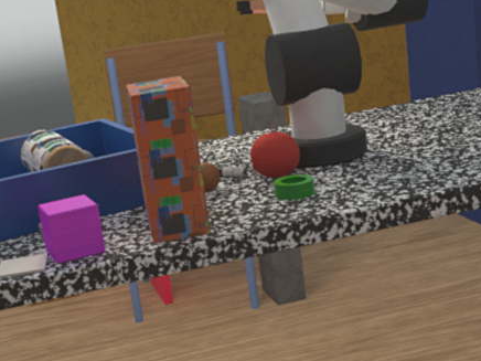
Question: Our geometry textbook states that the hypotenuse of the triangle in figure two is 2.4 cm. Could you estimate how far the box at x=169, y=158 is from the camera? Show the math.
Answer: Physical span: about 18.1 cm
Opposite edges: (157, 79), (182, 237)
Span in the image = sqrt((182 - 157)^2 + (237 - 79)^2) = 160 px
Focal length: about 900 px
Depth = focal length * physical span / span in the image = 900 * 18.1 / 160 = 101.8 cm
